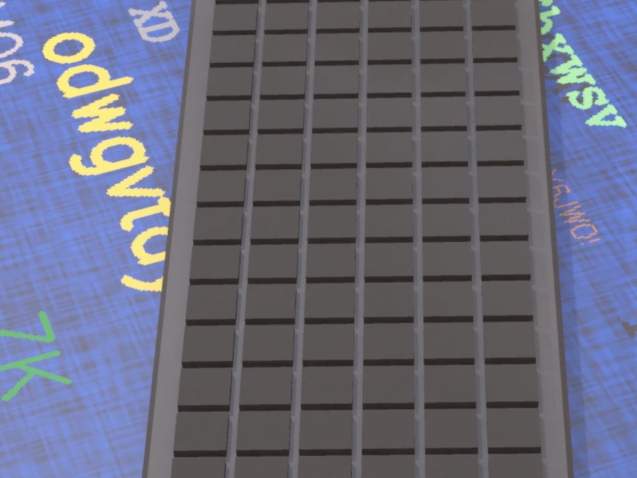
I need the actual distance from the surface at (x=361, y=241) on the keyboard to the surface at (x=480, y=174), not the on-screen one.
I get 5 cm.
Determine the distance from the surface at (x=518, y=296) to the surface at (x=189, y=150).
13.6 cm
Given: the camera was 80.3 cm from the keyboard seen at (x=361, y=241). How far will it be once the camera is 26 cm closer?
That comes to 54.3 cm.
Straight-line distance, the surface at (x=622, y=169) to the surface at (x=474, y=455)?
It comes to 16.1 cm.
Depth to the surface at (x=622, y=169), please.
84.6 cm.
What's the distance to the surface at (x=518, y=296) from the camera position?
The depth is 77.6 cm.
